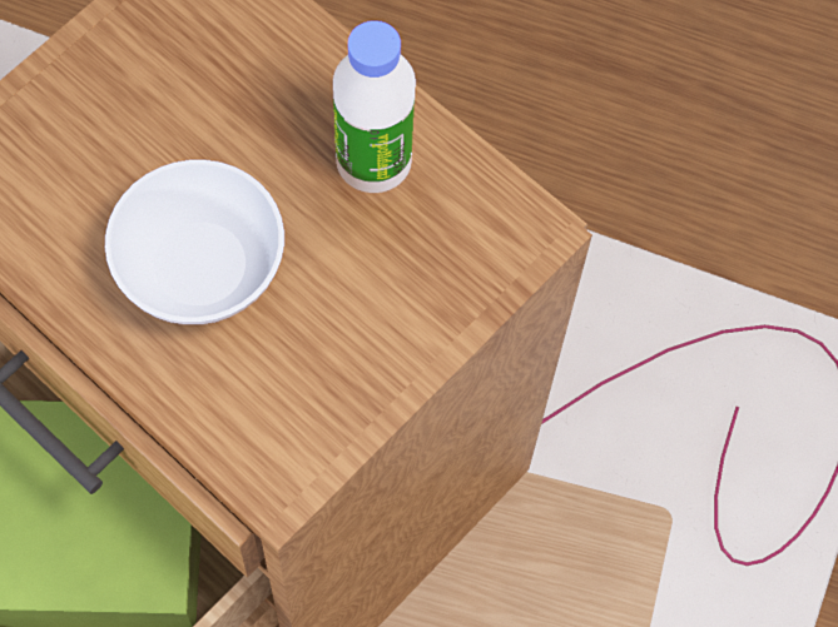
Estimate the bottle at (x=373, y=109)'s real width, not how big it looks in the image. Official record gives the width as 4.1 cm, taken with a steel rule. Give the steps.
True span ≈ 4.1 cm, as given
Answer: 4.1 cm
